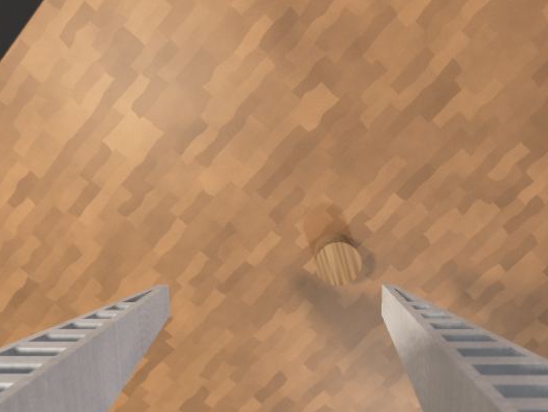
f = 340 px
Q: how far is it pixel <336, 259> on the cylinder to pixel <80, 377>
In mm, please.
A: Roughly 157 millimetres in a straight line.
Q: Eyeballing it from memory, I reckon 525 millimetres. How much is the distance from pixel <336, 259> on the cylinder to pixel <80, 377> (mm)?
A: Looks like 157 millimetres.
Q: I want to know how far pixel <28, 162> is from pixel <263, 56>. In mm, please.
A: Estimated: 176 millimetres.
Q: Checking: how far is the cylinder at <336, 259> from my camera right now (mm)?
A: The camera is 218 millimetres from the cylinder at <336, 259>.
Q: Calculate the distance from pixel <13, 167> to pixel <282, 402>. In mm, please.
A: Somewhere around 259 millimetres.
